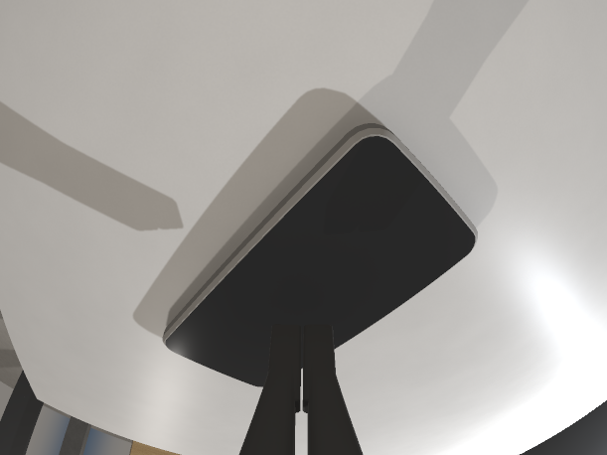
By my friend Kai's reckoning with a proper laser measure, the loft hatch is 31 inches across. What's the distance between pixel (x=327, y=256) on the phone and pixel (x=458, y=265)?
It's about 2.5 inches.

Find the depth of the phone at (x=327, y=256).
About 4.3 inches from the camera.

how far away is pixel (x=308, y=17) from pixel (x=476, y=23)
Roughly 2 inches.

